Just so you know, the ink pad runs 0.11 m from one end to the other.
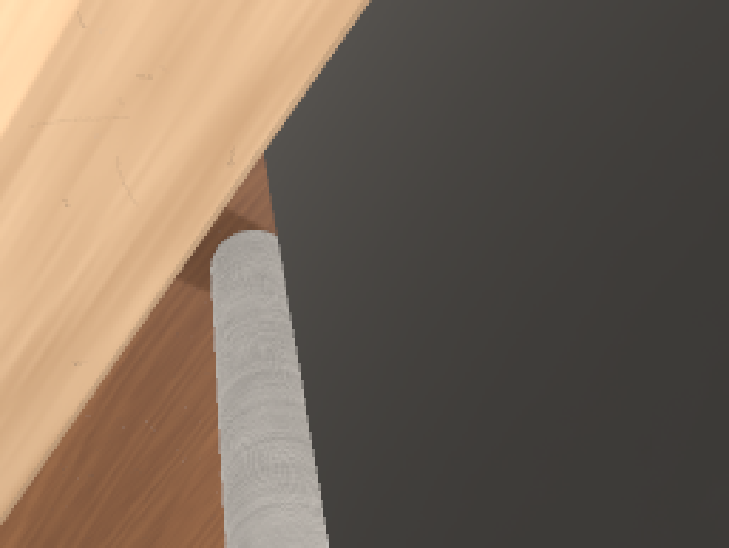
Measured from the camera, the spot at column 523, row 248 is 0.679 m away.
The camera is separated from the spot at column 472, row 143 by 0.806 m.
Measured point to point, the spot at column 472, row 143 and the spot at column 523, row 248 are 0.144 m apart.
